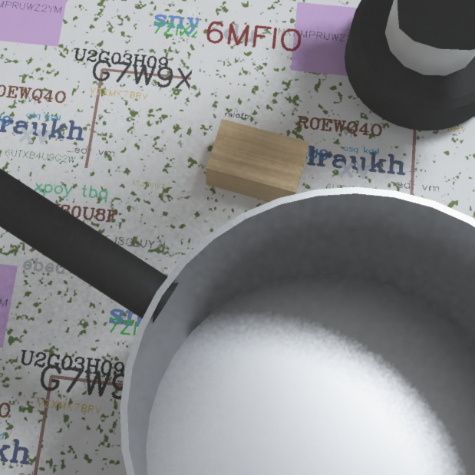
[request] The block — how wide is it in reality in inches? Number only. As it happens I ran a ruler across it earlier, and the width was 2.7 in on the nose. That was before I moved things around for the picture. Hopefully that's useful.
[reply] 2.7
